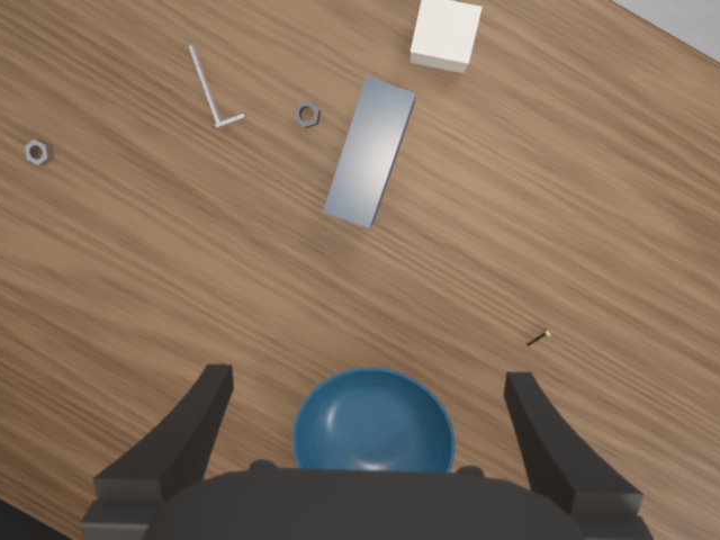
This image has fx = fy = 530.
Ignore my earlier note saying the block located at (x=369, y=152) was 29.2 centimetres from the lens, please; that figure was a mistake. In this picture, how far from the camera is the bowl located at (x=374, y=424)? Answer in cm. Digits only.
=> 48.2
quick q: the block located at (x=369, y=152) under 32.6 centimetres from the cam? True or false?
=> false
